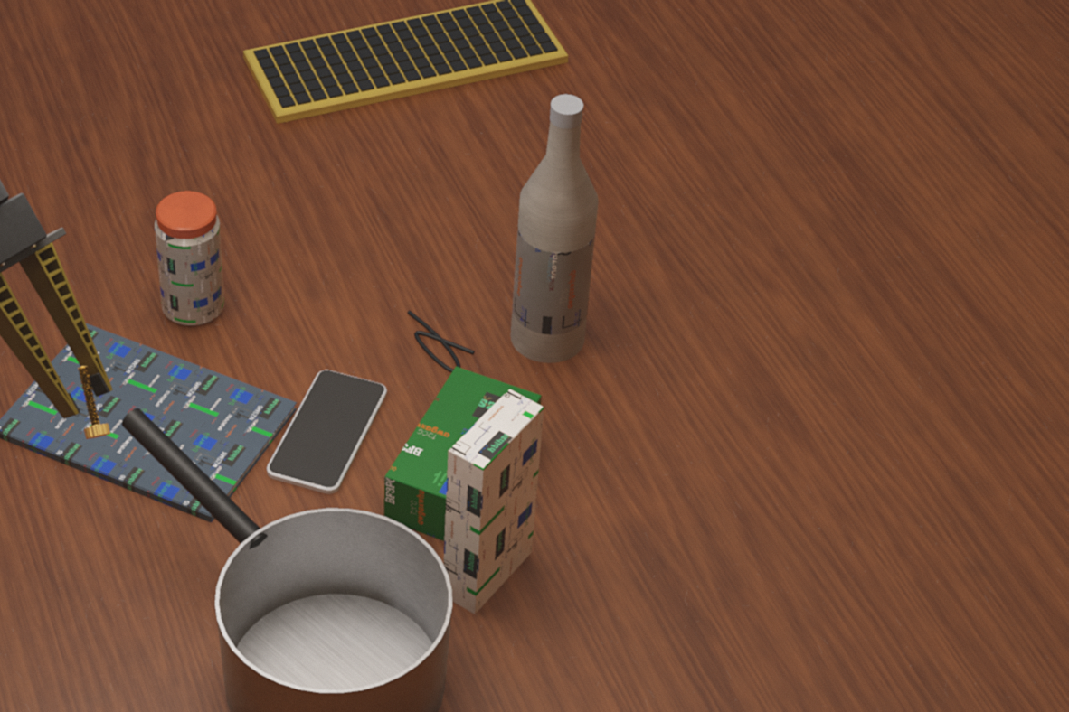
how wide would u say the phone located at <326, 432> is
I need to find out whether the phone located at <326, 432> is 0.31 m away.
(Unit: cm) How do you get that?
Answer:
Distance from the camera ≈ 213.3 cm
Opposite edges: (295, 415), (359, 447)
Size in pixels = sqrt((359 - 295)^2 + (447 - 415)^2) = 72 px
Focal length ≈ 2190 px
Real size = distance from the camera * size in pixels / focal length = 213.3 * 72 / 2190 = 7.0 cm
